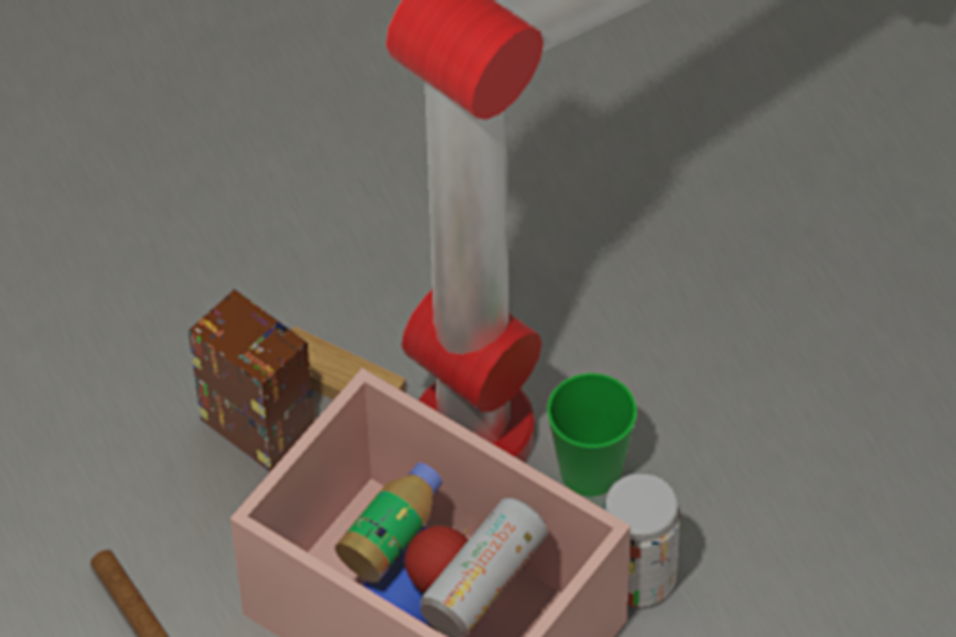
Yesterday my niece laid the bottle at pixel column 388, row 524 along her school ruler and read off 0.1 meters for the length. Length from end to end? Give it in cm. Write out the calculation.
Real size = 10.0 cm (given)
So the length is 10.0 cm.
